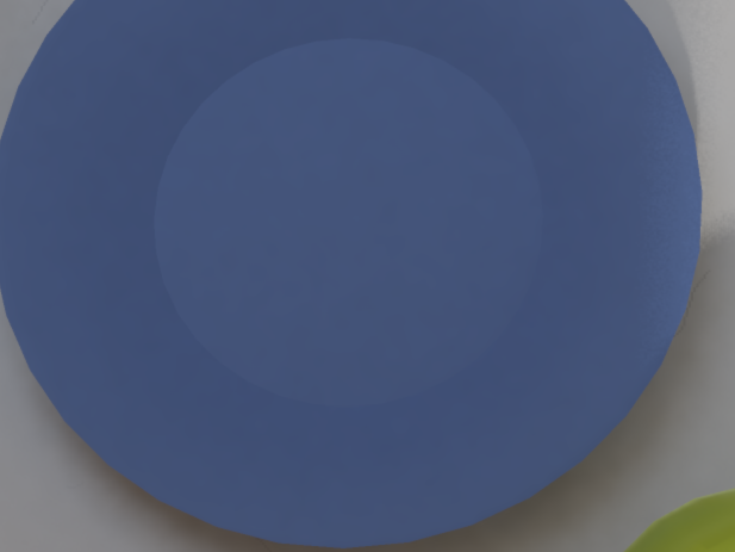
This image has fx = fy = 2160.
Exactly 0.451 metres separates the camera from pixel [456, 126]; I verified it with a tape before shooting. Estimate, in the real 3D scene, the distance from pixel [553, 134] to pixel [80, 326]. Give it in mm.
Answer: around 105 mm
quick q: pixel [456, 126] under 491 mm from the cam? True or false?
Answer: true
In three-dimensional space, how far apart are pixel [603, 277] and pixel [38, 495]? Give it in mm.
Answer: around 121 mm
